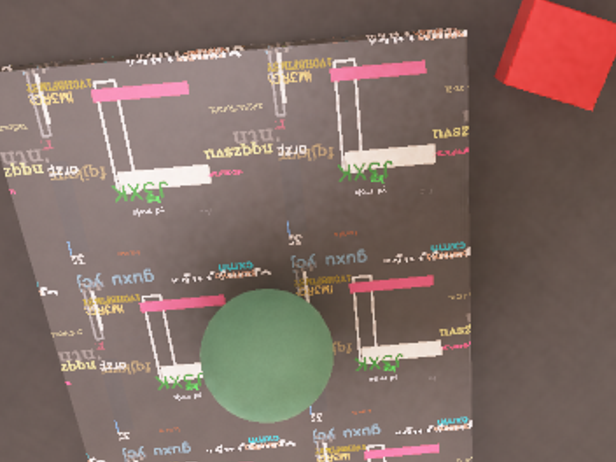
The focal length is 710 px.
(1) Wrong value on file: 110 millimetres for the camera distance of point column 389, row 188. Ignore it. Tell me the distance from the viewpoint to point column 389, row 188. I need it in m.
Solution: Approximately 0.231 m
